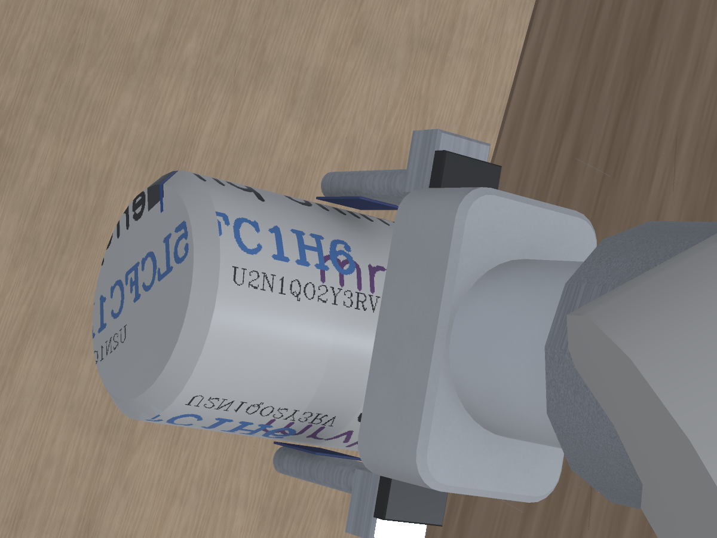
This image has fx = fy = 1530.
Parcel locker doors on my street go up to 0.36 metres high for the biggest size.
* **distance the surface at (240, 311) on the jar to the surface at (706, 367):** 0.21 metres
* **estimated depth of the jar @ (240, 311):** 0.47 metres
